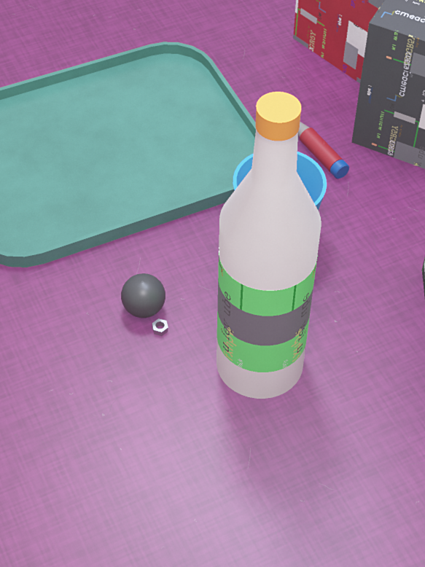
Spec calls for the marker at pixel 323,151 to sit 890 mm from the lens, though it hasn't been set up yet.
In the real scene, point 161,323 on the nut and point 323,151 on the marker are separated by 257 mm, point to point.
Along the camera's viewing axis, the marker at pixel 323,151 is 1132 mm out.
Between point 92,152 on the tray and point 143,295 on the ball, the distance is 218 mm.
